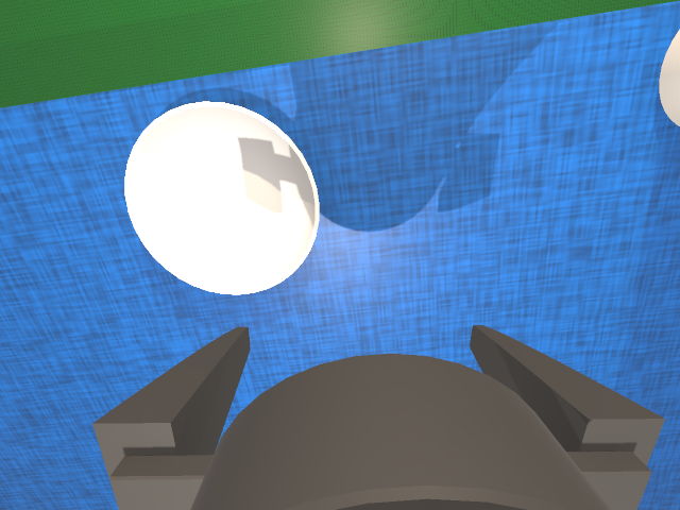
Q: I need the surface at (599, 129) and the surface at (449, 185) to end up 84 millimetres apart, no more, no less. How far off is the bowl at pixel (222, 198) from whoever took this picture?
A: 241 millimetres
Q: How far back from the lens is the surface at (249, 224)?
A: 248 millimetres
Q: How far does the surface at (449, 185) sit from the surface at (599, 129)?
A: 112 millimetres
